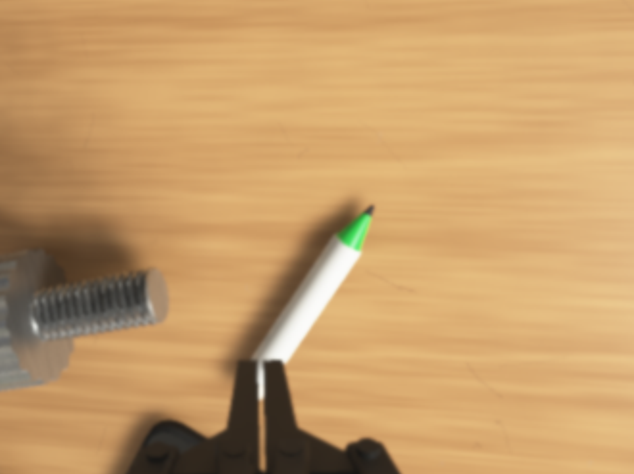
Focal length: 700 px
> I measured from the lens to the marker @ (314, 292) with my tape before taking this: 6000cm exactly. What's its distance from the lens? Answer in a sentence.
It looks closer to 25cm, so I'd double-check that 6000cm.
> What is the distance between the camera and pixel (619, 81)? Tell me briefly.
Maybe 23cm.
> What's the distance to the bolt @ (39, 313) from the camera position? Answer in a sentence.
The camera is 24cm from the bolt @ (39, 313).
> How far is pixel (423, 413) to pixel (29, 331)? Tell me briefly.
Approximately 14cm.
